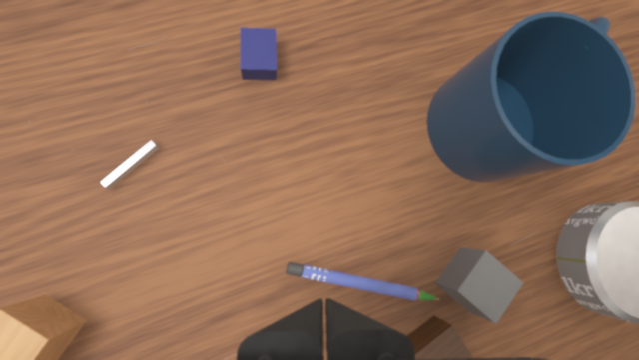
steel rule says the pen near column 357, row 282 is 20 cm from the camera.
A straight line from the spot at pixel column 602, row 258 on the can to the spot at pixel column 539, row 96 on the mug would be 9.8 cm long.
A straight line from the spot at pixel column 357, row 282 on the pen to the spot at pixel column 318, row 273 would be 2.3 cm long.
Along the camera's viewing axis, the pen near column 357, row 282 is 20 cm out.
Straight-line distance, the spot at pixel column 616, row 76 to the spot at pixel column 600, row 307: 12.5 cm.
